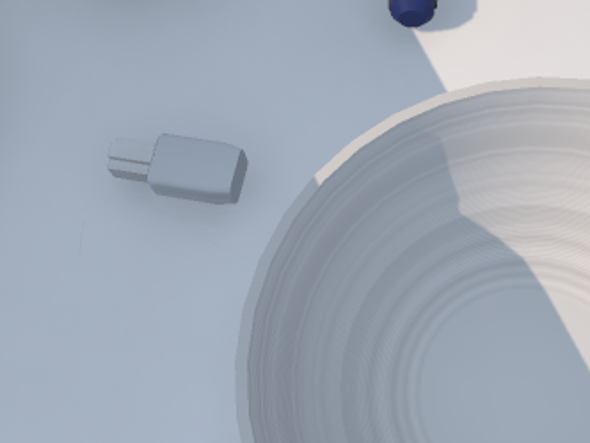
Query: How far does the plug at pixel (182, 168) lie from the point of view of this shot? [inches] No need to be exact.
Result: 10 inches
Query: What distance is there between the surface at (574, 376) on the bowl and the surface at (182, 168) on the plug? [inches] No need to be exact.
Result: 5 inches
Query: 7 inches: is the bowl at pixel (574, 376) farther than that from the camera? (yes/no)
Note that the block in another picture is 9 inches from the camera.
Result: yes
